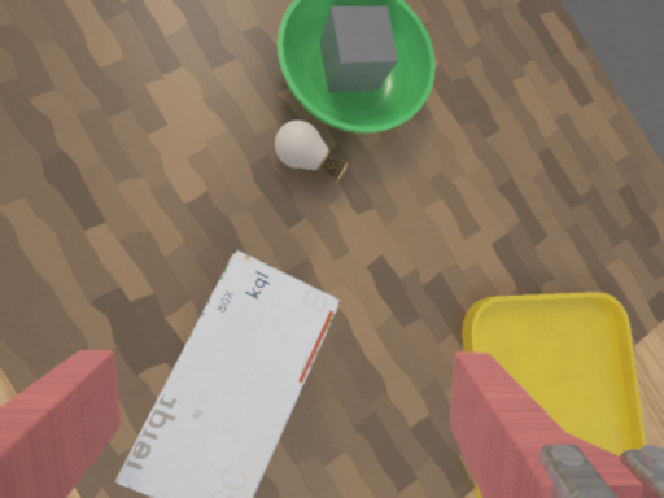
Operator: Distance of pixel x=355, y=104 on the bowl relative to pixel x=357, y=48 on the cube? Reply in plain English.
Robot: Straight-line distance, pixel x=357, y=48 on the cube to pixel x=355, y=104 on the bowl: 39 mm.
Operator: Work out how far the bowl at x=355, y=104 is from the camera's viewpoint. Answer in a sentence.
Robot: Along the camera's viewing axis, the bowl at x=355, y=104 is 277 mm out.
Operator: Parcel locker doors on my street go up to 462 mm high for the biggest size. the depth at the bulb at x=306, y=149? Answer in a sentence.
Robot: The z-distance from the camera to the bulb at x=306, y=149 is 244 mm.
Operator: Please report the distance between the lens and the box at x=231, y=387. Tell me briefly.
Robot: The camera depth at the box at x=231, y=387 is 149 mm.
